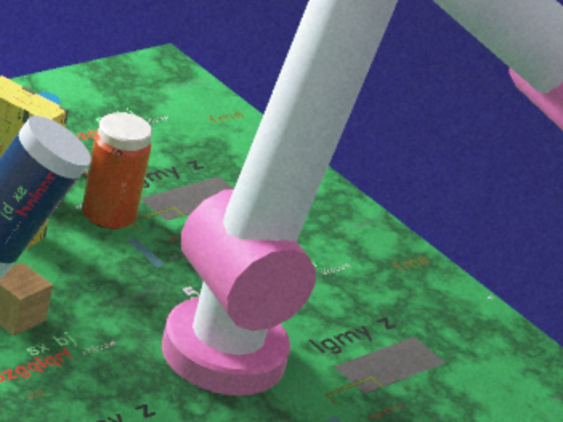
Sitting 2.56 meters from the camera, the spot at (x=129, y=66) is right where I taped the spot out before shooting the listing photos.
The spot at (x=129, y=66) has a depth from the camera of 2.56 meters.
